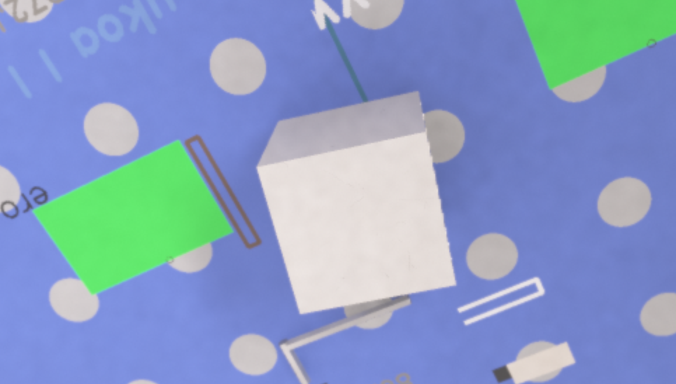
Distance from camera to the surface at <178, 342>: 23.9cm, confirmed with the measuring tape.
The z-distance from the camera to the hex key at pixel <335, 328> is 23.1cm.
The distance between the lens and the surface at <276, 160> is 17.6cm.
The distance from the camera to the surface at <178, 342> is 23.9cm.
